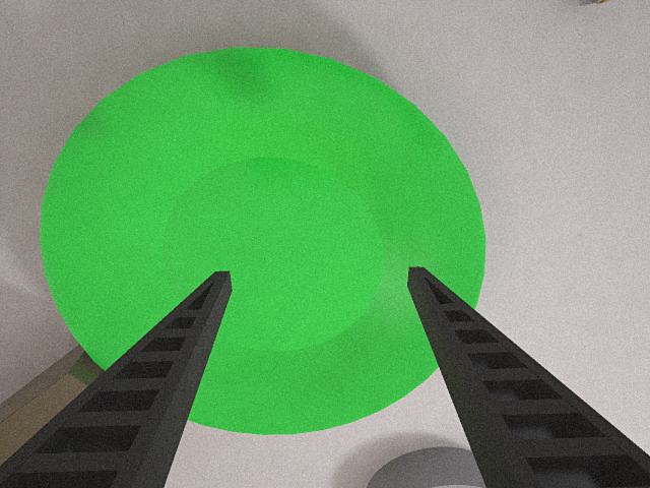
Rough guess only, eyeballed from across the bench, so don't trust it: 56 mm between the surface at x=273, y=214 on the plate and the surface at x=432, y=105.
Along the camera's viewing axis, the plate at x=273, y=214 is 162 mm out.
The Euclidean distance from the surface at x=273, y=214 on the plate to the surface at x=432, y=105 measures 78 mm.
